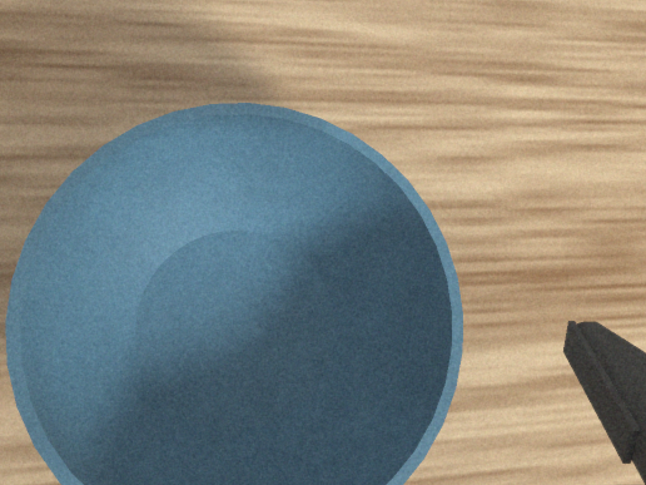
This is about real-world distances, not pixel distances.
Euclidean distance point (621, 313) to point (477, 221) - 5.8 cm.
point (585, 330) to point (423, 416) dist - 6.2 cm.
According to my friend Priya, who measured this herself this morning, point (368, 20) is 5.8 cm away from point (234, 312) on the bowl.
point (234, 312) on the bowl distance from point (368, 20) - 5.8 cm.
